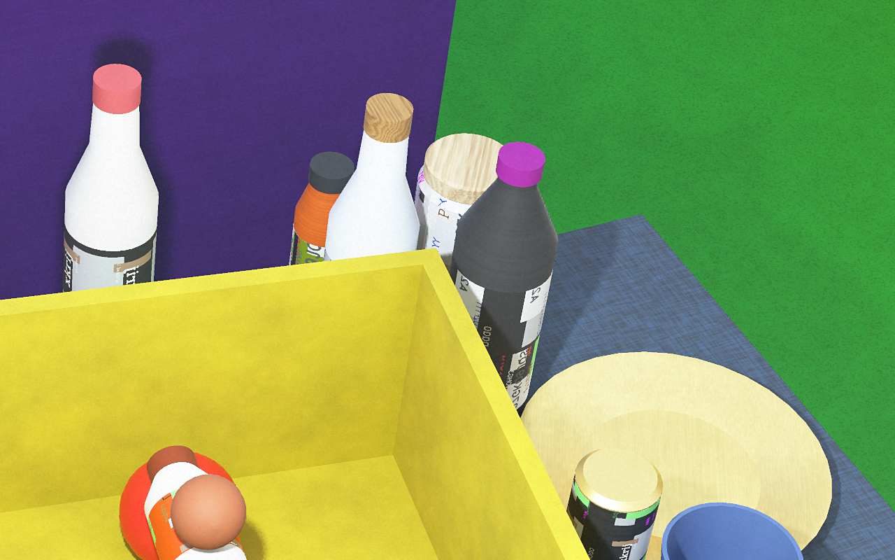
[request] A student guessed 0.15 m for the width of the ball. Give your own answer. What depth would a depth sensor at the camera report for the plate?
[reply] ~1.65 m
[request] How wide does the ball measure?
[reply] ~0.04 m
